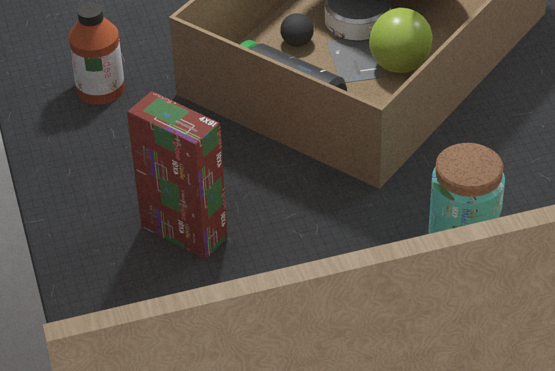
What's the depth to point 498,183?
1.53 m.
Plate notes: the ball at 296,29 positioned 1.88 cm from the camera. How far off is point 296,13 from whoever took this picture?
1.89 m.
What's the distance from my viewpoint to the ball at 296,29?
Roughly 1.88 m. The 1.88 cm figure must have the wrong number or unit.
